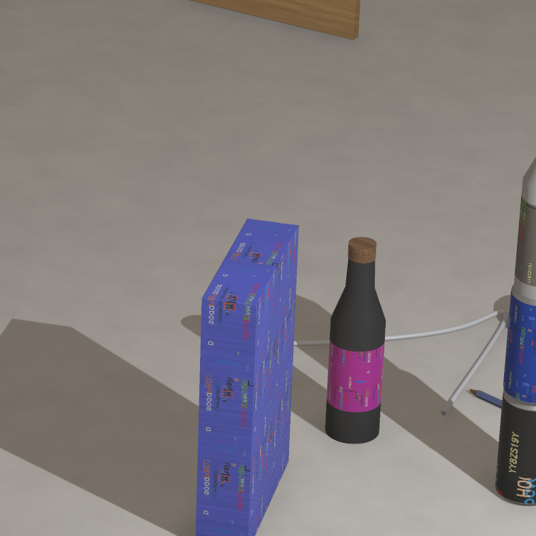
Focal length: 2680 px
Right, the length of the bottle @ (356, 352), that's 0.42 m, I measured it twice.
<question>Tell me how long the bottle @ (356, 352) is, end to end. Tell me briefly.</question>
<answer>Along its longest axis, the bottle @ (356, 352) measures 0.42 m.</answer>
